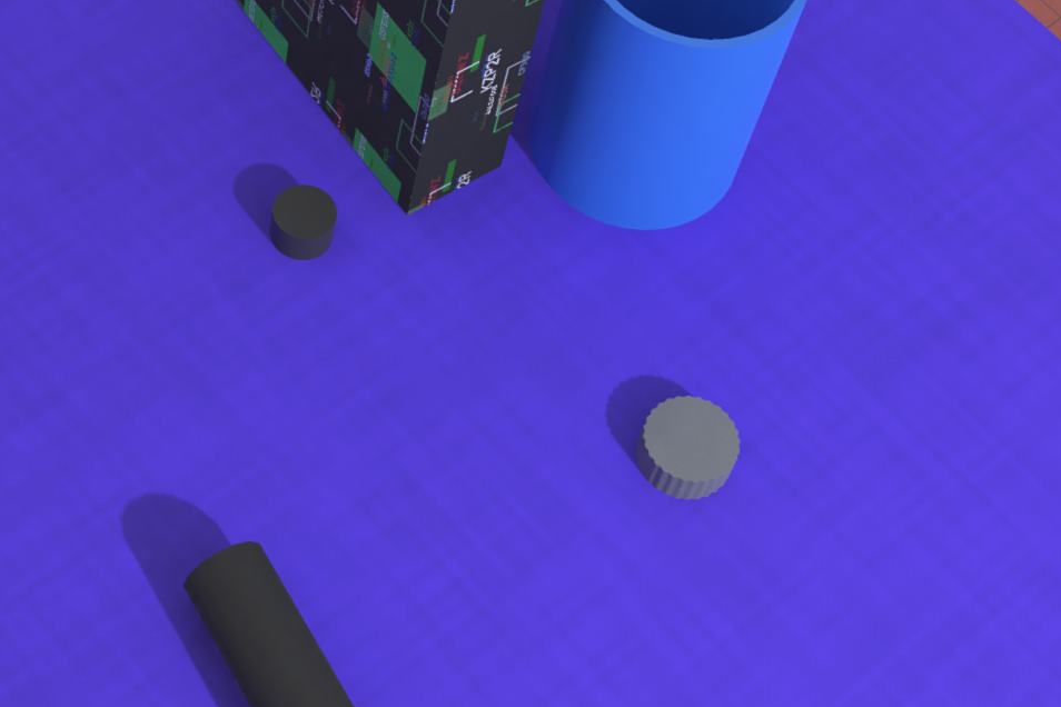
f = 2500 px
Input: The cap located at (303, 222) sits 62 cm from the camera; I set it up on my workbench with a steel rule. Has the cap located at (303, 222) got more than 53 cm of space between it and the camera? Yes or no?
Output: Yes.
